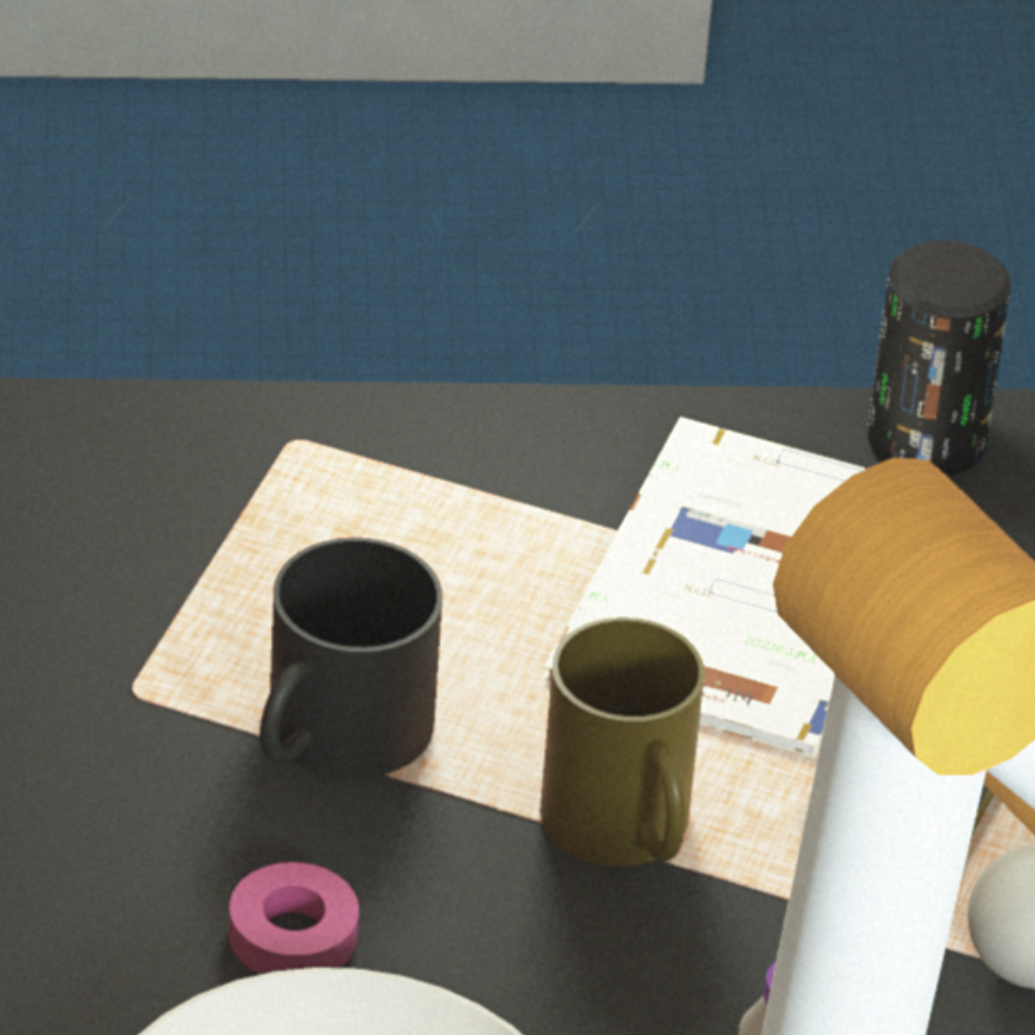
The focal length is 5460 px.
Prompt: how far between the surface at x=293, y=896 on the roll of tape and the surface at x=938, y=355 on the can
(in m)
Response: Roughly 0.49 m in a straight line.

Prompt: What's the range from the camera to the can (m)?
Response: I'd estimate 2.96 m.

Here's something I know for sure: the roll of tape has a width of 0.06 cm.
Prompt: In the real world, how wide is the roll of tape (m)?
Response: That 0.06 cm doesn't fit this picture. I'd estimate 0.06 m.

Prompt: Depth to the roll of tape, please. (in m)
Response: I'd estimate 2.77 m.

